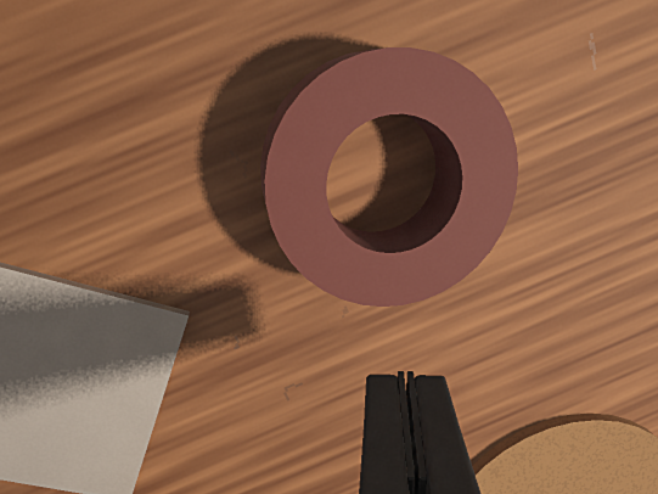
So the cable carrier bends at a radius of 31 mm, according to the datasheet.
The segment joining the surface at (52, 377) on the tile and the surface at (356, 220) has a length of 89 mm.
